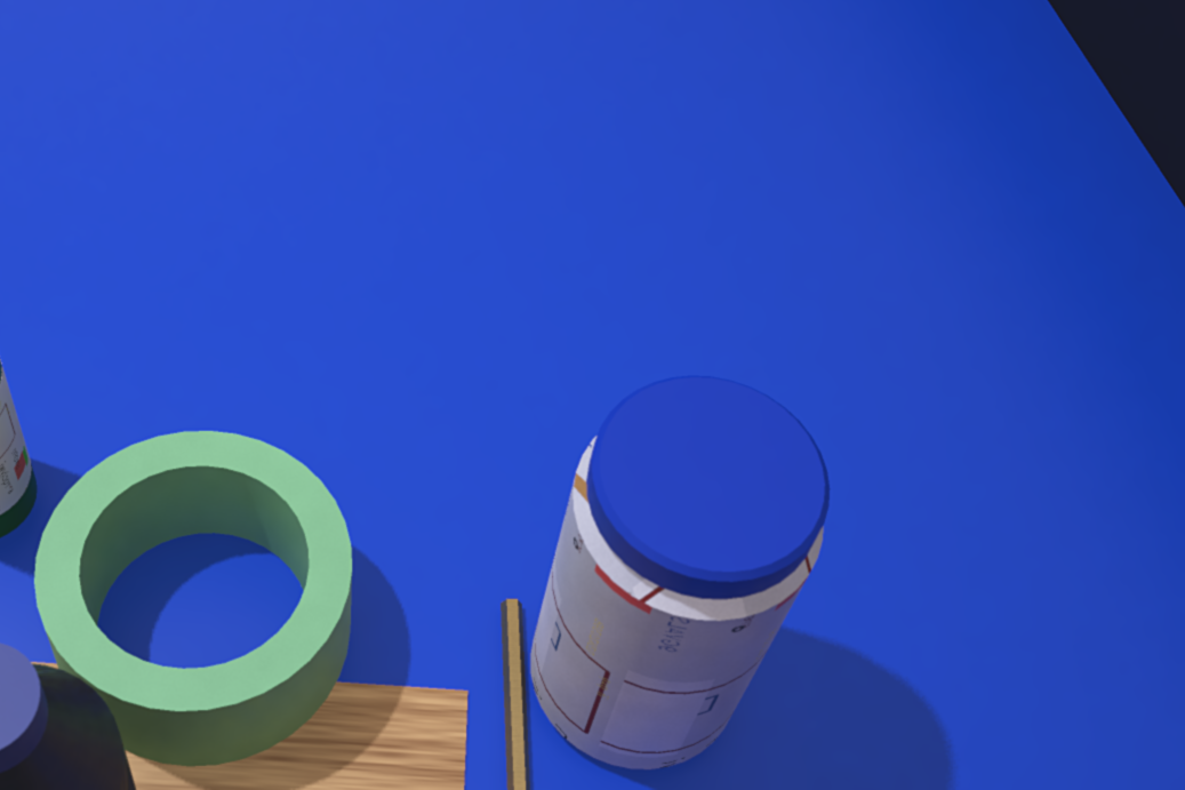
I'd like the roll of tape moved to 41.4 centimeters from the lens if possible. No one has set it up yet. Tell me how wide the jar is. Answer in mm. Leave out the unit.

71

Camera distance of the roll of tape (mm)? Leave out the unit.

557

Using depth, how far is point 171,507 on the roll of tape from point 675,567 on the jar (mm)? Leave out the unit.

210

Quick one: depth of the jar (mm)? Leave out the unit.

424

